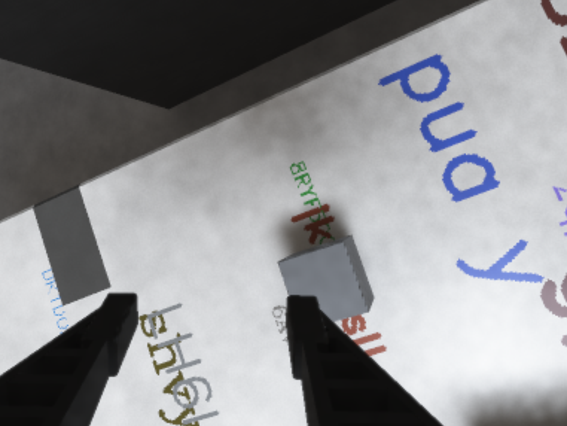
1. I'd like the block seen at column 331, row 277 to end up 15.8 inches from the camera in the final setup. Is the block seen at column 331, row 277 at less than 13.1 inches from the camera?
yes
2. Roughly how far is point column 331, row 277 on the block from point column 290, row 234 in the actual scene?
1.6 inches
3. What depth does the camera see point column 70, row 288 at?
11.1 inches
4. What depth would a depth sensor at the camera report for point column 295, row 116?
9.8 inches
